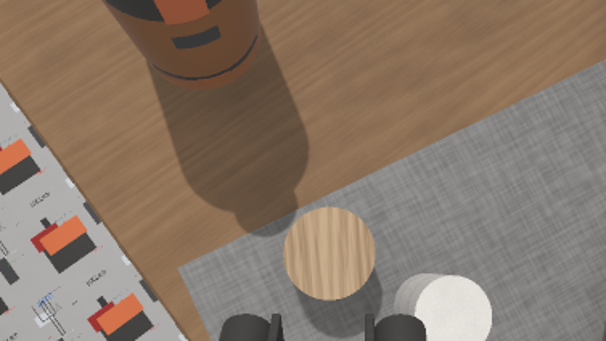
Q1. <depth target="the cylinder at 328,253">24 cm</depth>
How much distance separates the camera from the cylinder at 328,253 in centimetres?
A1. 24 cm

